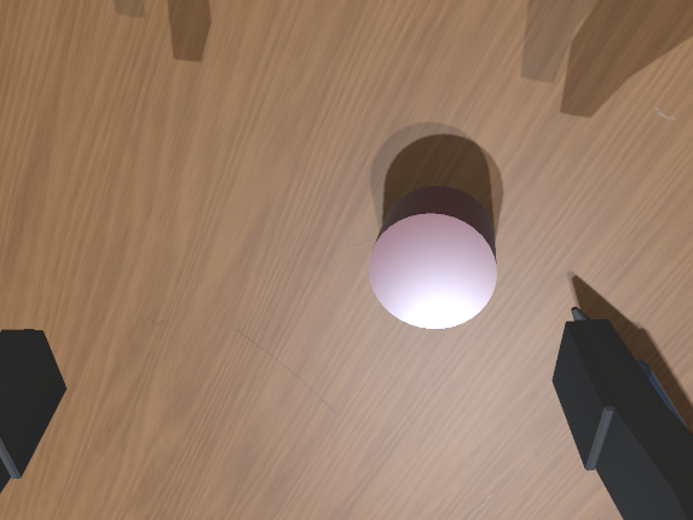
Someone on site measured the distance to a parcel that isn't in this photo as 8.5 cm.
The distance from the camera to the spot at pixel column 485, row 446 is 21.8 cm.
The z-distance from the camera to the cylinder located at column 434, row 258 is 16.6 cm.
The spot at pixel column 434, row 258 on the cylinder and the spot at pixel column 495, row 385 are 6.5 cm apart.
